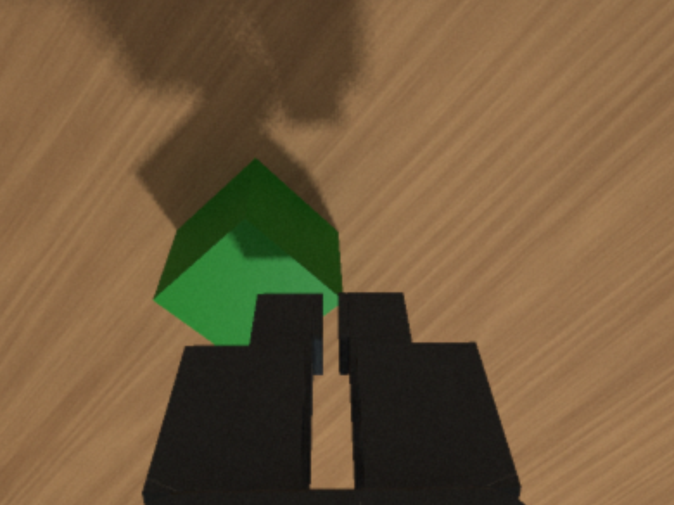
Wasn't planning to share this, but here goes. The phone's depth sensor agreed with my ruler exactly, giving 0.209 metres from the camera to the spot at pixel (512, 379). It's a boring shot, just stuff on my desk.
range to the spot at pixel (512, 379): 0.209 metres.
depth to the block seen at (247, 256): 0.142 metres.
